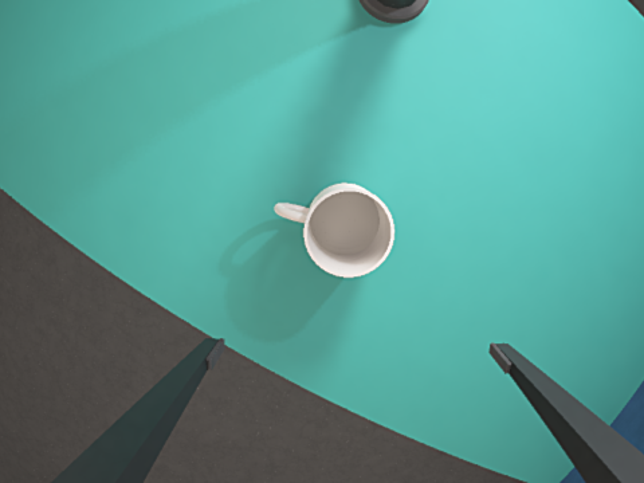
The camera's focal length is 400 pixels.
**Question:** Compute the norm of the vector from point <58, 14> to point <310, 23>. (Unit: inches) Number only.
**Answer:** 14.7

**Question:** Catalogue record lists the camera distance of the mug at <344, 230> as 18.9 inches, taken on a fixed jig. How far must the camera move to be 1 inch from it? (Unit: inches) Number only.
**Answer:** 17.9

